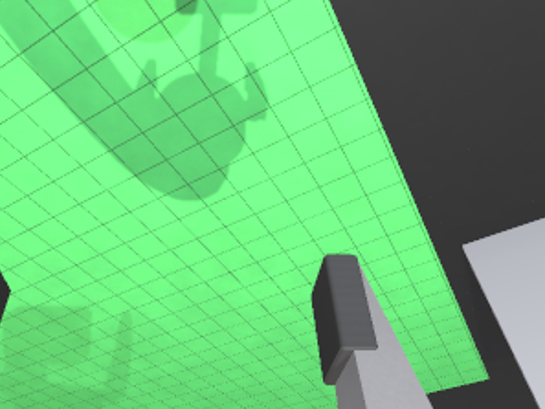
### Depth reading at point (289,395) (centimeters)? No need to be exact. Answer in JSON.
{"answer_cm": 100}

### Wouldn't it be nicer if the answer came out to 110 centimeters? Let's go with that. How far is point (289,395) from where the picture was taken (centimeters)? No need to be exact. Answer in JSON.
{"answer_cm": 100}

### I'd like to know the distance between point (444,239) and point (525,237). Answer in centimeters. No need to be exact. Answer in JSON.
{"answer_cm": 29}

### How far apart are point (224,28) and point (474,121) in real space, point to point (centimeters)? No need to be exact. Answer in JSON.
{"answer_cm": 144}

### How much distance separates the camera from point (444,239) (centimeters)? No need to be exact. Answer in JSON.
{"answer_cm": 211}

